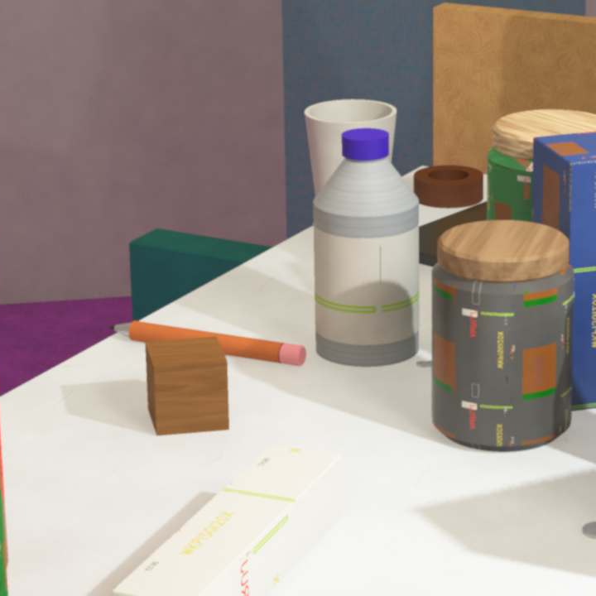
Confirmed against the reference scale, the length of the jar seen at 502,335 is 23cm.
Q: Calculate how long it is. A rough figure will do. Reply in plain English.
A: Based on your figure, 23cm.
